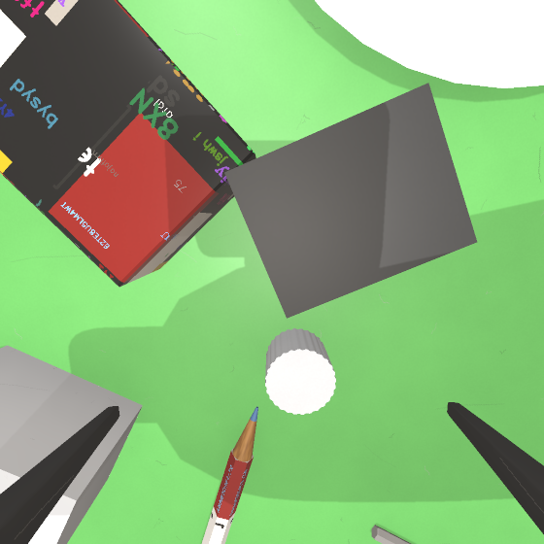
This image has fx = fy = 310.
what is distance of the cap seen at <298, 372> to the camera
About 11.2 cm.

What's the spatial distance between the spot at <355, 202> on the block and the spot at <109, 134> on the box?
About 6.8 cm.

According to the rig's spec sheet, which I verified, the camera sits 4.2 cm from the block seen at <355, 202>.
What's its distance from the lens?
4.2 cm.

